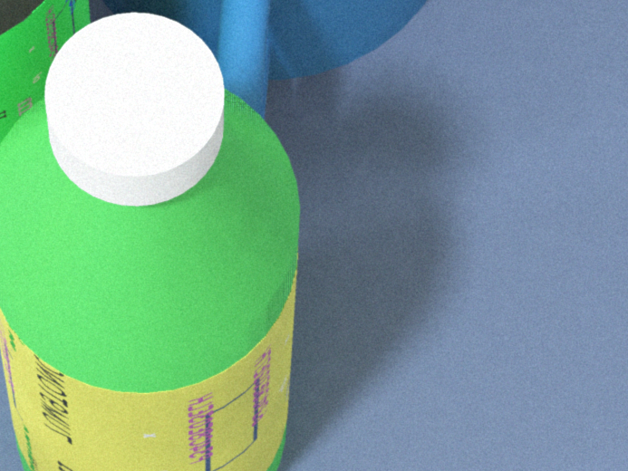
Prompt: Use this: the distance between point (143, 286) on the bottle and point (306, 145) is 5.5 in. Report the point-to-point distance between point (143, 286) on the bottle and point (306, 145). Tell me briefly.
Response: Straight line: 5.5 in.

